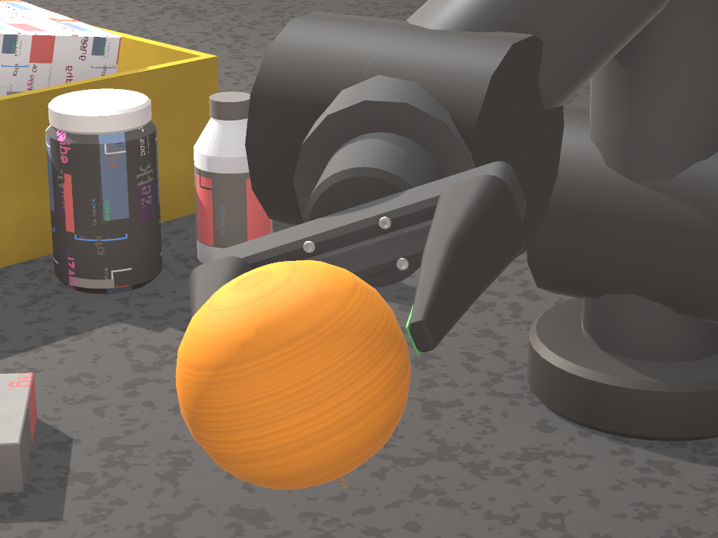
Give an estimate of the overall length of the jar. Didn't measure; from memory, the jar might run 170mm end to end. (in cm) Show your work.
Depth: about 107.7 cm
Opposite edges: (98, 89), (111, 292)
Apparent size = sqrt((111 - 98)^2 + (292 - 89)^2) = 203 px
Focal length: about 1600 px
Real size = depth * apparent size / focal length = 107.7 * 203 / 1600 = 13.7 cm
